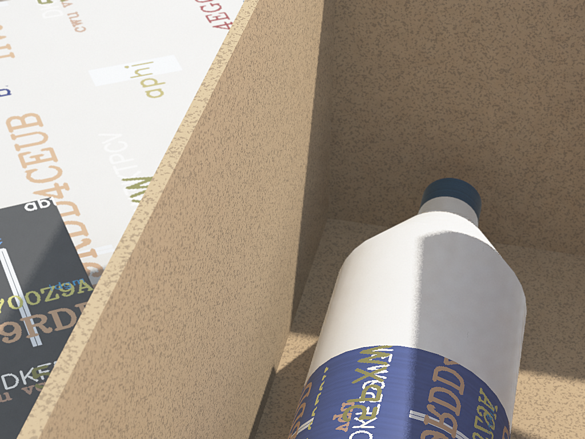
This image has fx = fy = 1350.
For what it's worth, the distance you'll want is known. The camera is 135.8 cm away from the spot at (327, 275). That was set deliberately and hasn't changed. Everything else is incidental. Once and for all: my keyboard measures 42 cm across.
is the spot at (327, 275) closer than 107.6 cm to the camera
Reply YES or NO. NO.
